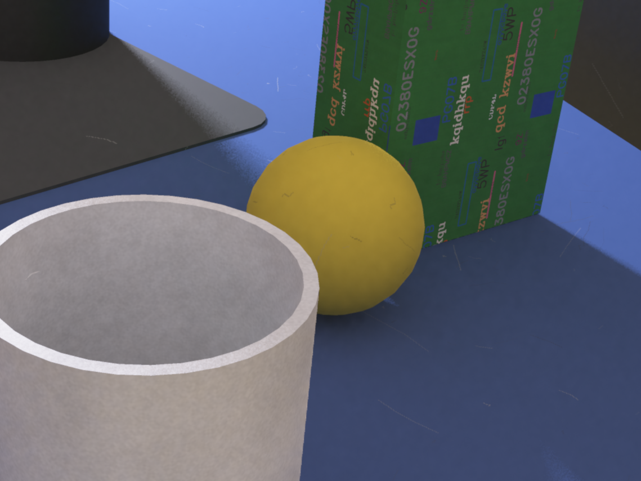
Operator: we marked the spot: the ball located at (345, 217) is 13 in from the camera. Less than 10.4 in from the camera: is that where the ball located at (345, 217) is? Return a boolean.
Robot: False
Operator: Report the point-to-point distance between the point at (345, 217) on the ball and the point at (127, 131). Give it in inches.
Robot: Approx. 6.8 in
